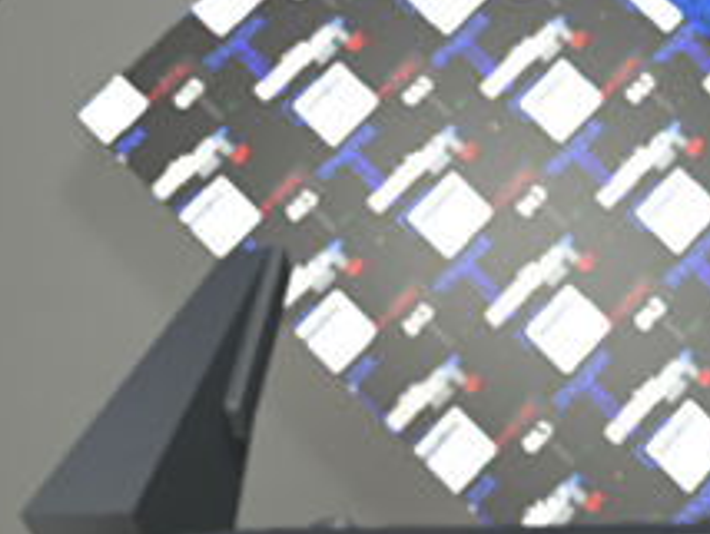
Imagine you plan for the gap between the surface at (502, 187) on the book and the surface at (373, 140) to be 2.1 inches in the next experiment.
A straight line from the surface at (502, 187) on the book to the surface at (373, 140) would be 1.8 inches long.
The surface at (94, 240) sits 13.3 inches from the camera.
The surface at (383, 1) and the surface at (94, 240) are 5 inches apart.
